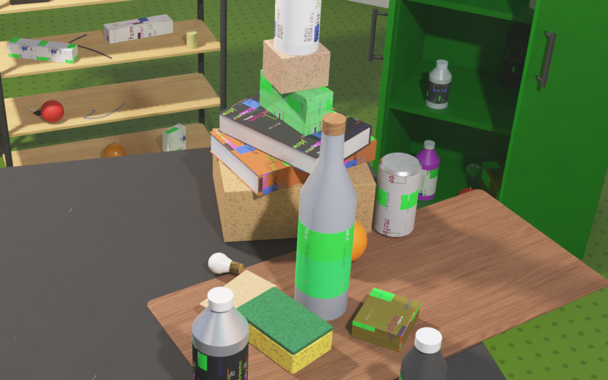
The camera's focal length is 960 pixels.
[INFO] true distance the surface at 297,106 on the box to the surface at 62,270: 42.2cm.
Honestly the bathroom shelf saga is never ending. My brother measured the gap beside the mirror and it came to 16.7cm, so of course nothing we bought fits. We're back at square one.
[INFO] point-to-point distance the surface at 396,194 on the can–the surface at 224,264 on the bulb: 28.5cm.
